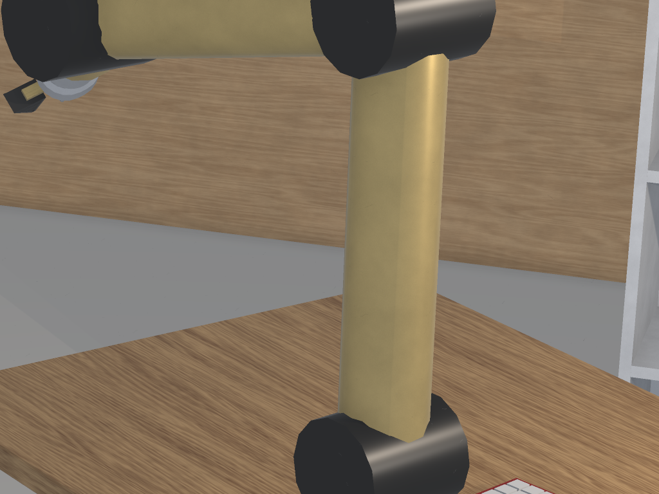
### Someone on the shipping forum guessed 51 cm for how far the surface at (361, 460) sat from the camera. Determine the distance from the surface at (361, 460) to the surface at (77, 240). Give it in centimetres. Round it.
Roughly 317 cm in a straight line.

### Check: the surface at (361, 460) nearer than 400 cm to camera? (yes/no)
yes

